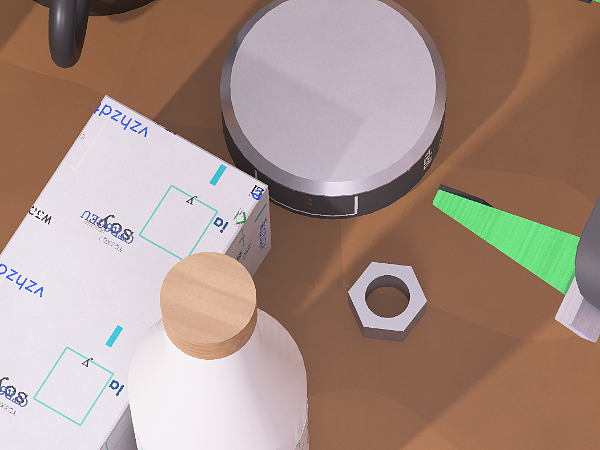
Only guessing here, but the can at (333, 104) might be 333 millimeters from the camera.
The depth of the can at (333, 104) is 1375 millimeters.
